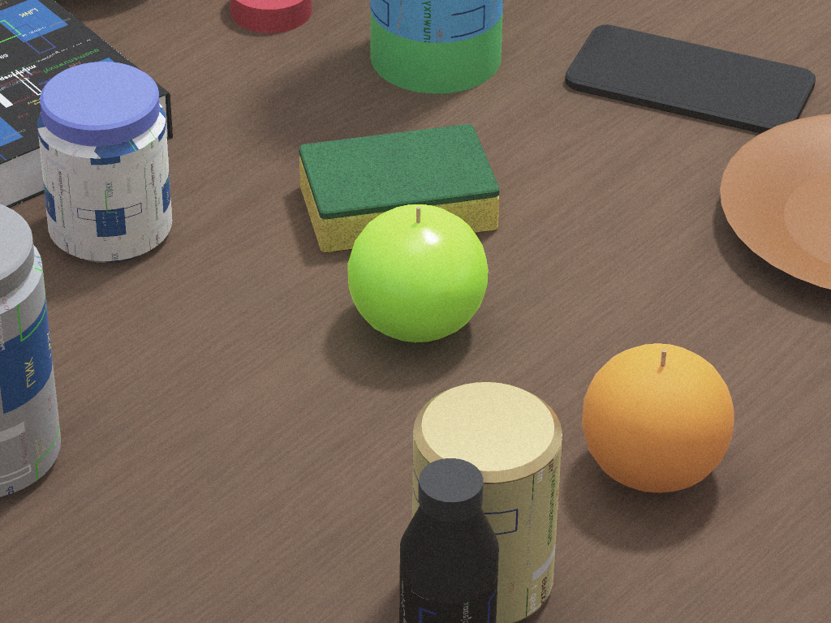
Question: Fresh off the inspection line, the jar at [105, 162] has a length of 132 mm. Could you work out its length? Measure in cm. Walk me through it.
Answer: Real size ≈ 13.2 cm (as stated)
So the length is 13.2 cm.
